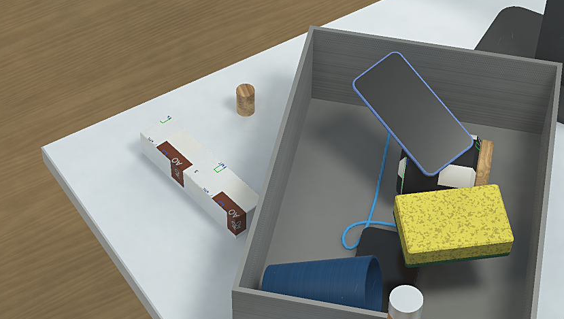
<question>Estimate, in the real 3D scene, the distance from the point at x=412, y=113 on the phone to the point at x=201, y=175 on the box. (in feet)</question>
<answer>0.8ft</answer>
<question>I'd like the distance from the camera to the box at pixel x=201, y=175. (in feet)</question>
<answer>5ft</answer>
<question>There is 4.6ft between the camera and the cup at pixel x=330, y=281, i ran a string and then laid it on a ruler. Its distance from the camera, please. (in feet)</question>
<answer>4.6ft</answer>
